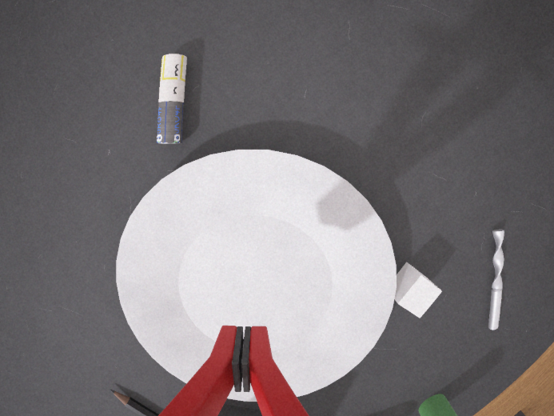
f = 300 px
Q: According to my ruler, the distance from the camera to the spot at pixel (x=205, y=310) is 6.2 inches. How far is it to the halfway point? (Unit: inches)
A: 3.1 inches
